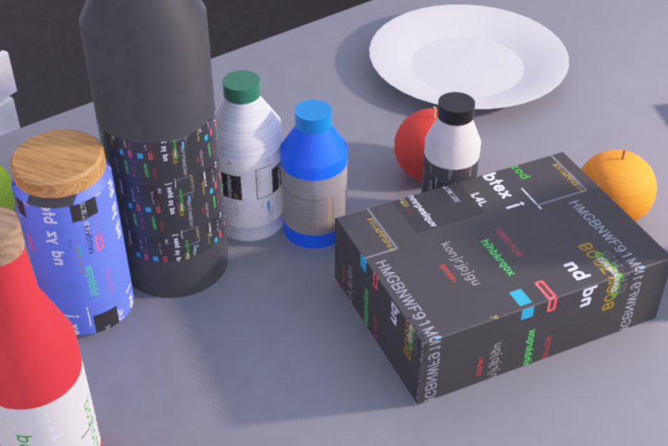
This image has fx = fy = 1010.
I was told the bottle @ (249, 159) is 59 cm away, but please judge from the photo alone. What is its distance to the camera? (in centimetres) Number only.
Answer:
81.5
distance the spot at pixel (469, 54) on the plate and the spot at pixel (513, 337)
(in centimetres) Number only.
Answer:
44.9
